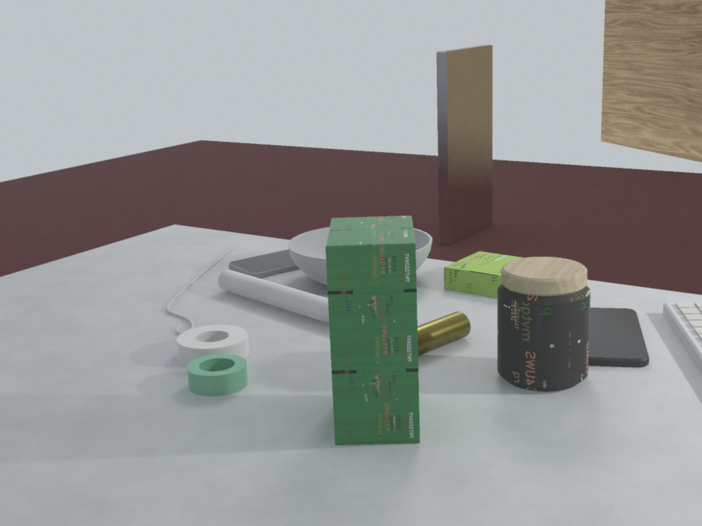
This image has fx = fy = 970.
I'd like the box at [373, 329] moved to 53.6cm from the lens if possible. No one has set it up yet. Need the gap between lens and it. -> 70.8cm
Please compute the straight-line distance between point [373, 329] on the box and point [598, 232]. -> 354.2cm
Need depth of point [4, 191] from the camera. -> 555.5cm
